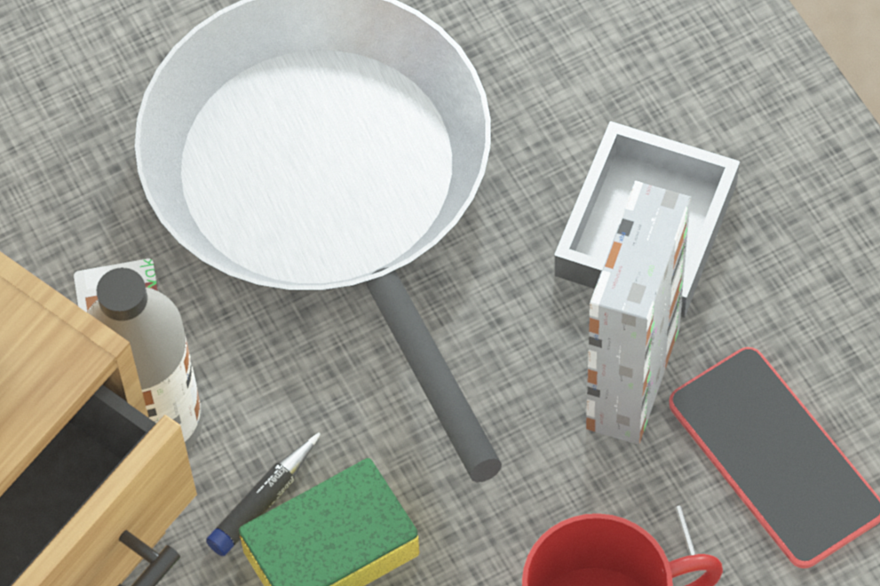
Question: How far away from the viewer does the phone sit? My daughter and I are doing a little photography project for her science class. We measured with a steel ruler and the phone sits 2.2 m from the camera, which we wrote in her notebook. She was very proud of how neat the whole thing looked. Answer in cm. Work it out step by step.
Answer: Depth = 220.0 cm (from the question)
There's nothing to calculate: the depth is 220.0 cm.
